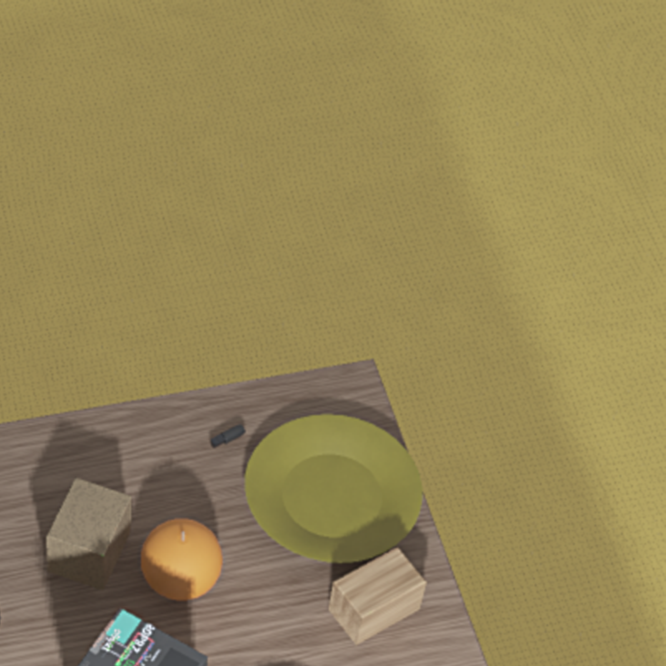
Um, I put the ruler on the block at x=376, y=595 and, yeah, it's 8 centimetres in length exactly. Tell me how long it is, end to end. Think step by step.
Real span ~ 8.0 cm (as stated)
So the length is 8.0 cm.
